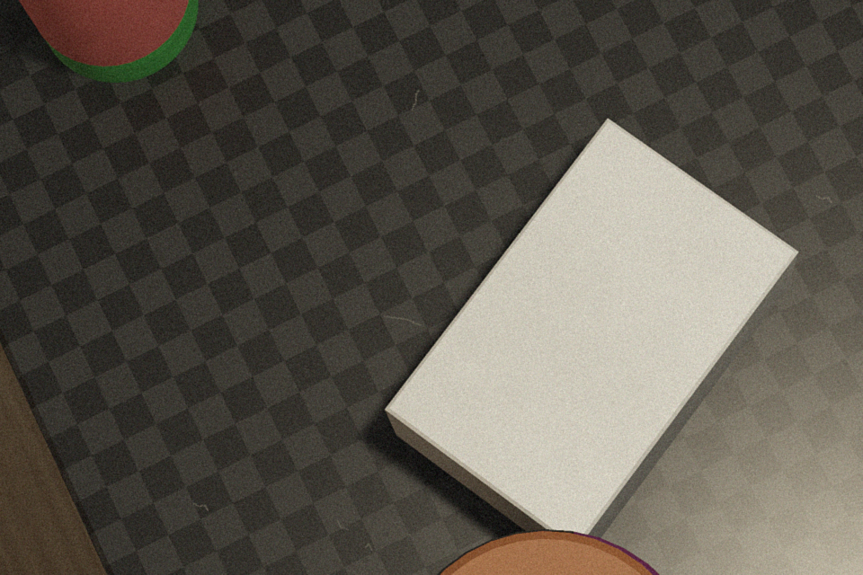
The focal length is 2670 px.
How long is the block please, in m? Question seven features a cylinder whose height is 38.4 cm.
0.097

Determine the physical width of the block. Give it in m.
0.064

